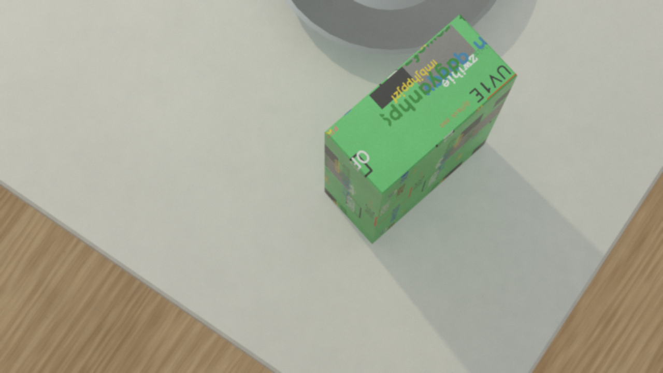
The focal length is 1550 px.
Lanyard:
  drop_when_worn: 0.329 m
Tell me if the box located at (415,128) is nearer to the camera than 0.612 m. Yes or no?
No.
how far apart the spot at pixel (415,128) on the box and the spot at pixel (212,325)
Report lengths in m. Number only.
0.21
